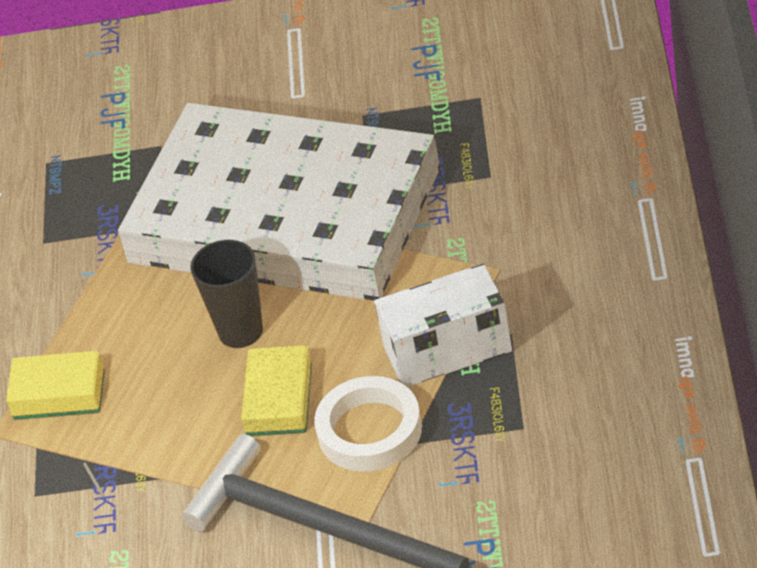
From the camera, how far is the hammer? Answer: around 2.63 m
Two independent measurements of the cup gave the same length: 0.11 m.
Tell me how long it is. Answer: 0.11 m
